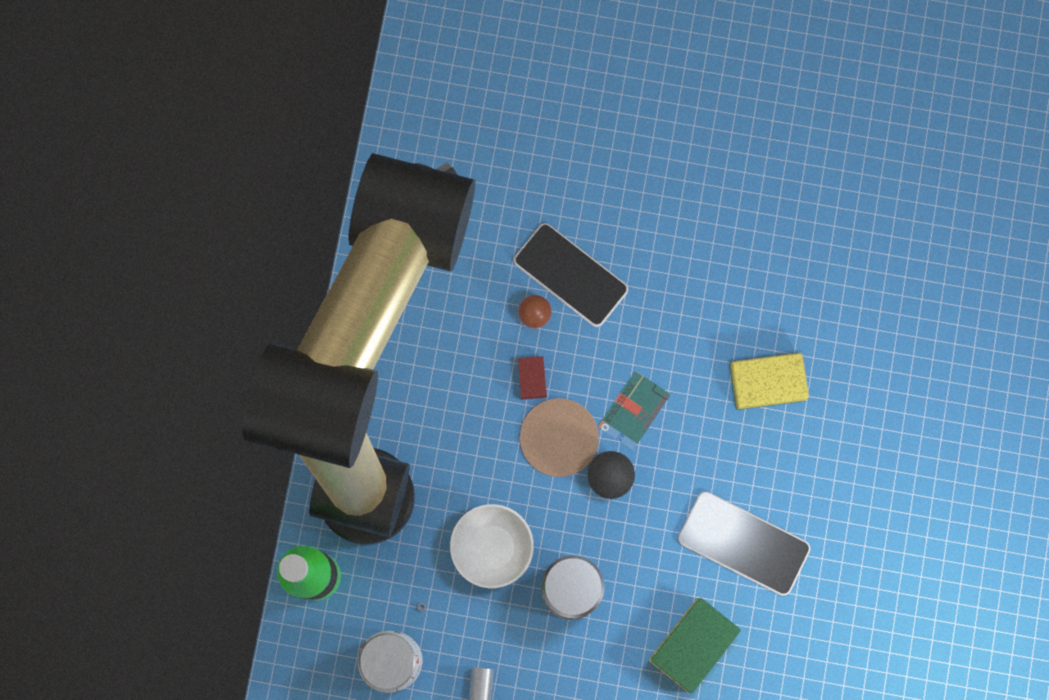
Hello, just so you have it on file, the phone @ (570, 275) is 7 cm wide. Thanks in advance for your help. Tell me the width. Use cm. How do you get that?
True size ≈ 7.0 cm, as given
Answer: 7.0 cm
